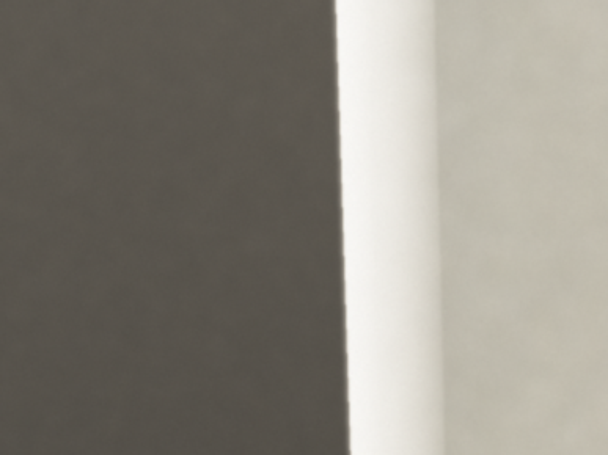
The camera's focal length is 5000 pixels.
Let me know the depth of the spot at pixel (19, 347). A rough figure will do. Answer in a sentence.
The camera is 1.24m from the spot at pixel (19, 347).
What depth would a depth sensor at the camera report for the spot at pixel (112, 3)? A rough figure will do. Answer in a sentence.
It's roughly 1.19m from the lens.
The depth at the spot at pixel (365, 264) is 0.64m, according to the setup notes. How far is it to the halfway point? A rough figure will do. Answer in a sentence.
That comes to 0.32m.
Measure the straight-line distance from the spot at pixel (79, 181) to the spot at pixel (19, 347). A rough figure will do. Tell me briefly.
Straight line: 0.05m.
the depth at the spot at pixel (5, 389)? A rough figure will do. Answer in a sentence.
The depth is 1.24m.
